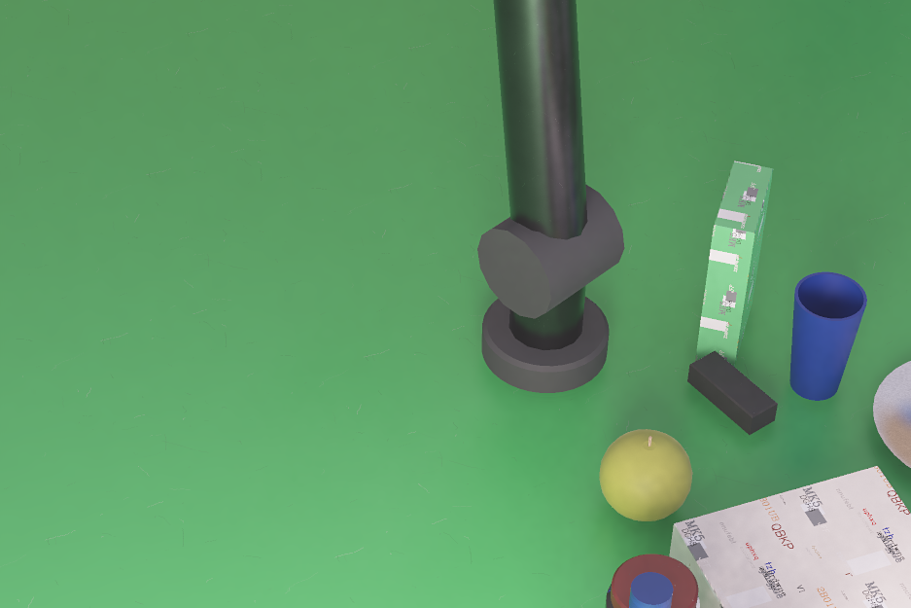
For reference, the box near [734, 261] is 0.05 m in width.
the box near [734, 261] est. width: 0.05 m
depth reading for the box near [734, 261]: 2.22 m
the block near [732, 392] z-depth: 2.25 m
